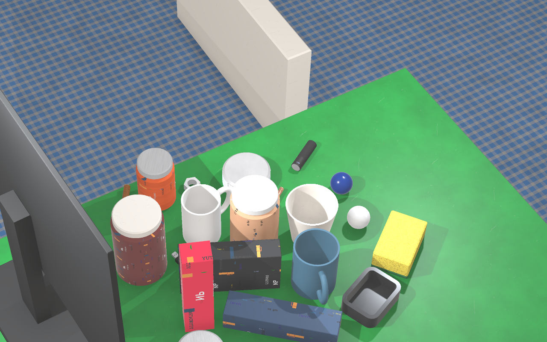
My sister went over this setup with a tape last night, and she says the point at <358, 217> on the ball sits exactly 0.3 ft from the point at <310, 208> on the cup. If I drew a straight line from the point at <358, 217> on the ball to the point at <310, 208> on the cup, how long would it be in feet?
0.3 ft
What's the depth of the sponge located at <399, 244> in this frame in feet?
7.1 ft
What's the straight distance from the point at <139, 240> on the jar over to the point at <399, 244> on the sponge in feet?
1.6 ft
